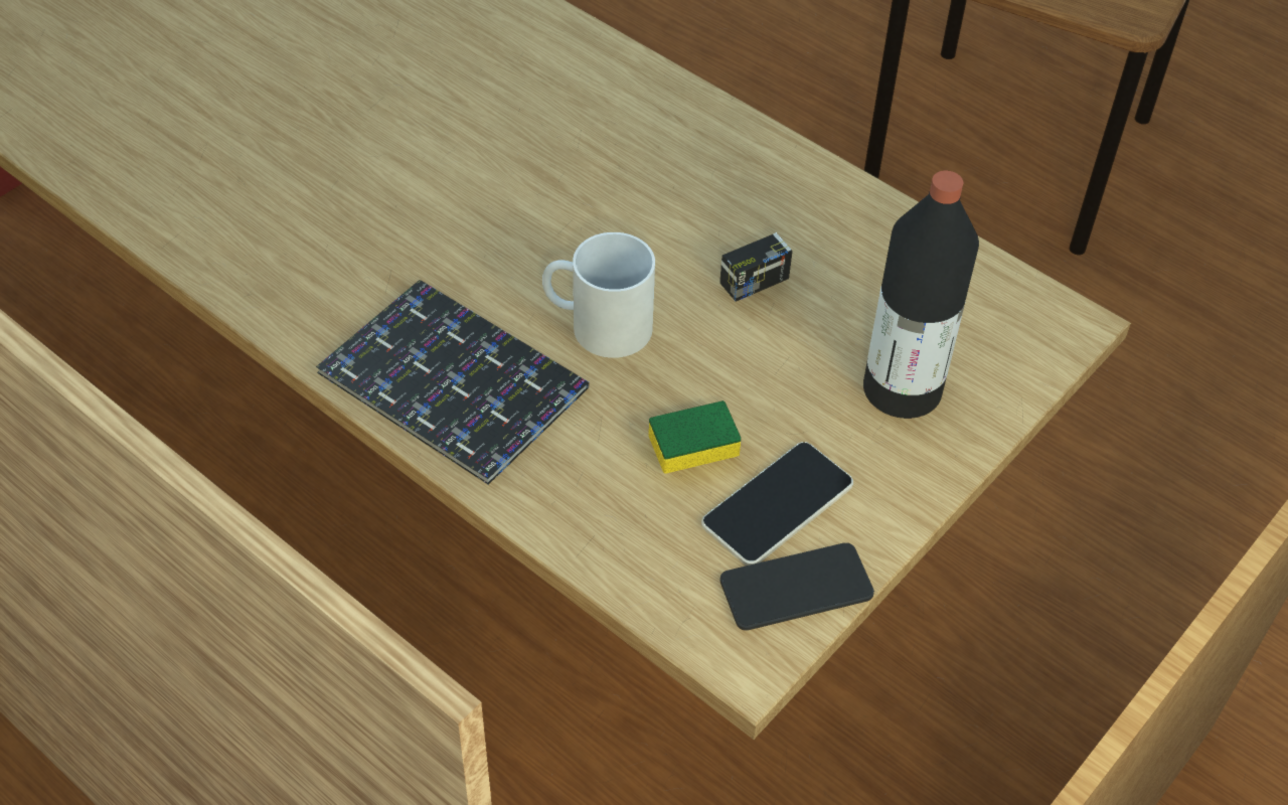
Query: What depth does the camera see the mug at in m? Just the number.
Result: 1.85
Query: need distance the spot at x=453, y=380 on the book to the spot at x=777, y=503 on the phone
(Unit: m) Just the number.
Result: 0.38
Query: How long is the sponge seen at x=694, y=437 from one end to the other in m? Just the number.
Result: 0.09
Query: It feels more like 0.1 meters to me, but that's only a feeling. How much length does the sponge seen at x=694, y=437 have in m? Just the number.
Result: 0.09
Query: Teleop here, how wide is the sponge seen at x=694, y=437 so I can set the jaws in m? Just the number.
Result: 0.06
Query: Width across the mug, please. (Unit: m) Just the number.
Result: 0.11
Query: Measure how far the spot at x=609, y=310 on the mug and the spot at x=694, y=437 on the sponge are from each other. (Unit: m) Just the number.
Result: 0.17
